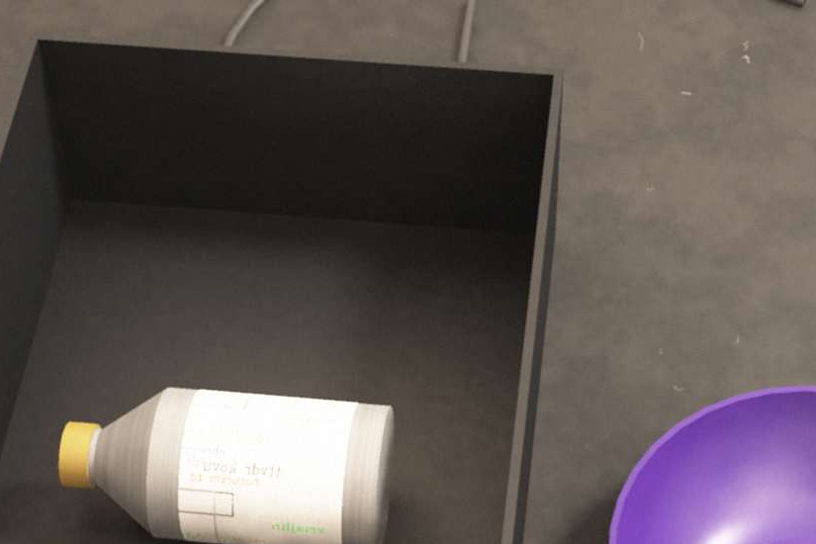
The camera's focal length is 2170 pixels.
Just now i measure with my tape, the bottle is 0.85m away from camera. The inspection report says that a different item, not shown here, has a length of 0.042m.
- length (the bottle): 0.134m
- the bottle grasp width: 0.06m
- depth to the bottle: 0.85m
